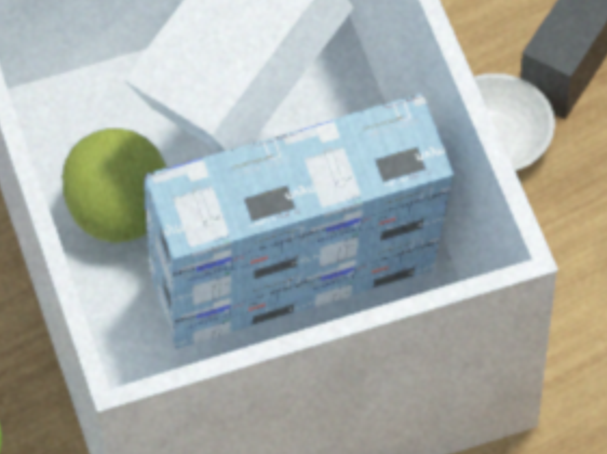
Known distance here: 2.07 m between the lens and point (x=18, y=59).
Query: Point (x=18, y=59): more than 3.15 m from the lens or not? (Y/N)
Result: N.
